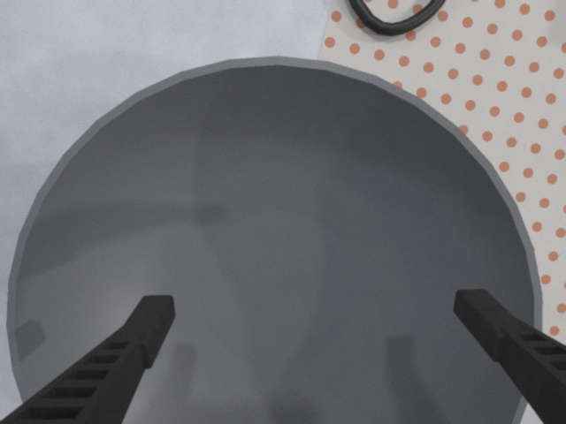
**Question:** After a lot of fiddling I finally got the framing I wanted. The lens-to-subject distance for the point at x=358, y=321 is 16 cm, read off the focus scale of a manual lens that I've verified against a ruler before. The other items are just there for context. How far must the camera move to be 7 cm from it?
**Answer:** 9 cm

